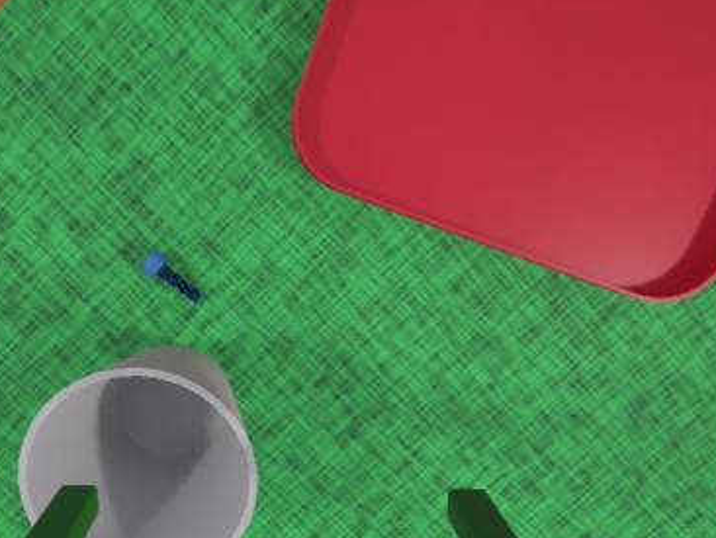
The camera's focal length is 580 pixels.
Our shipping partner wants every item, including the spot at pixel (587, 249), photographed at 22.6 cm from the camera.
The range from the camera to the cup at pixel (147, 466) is 27 cm.
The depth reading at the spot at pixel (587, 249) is 30.9 cm.
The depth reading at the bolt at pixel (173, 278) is 27 cm.
